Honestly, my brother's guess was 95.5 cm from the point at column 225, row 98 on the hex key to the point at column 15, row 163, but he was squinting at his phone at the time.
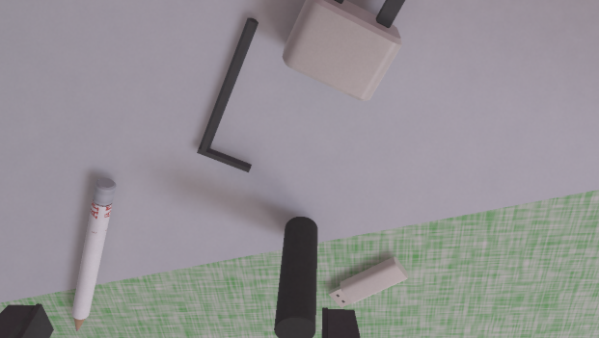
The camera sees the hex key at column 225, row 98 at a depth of 24.2 cm.
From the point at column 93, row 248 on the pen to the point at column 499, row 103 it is 22.8 cm.
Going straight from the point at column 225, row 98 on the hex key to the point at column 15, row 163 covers 12 cm.
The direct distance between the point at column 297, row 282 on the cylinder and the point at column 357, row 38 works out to 11.3 cm.
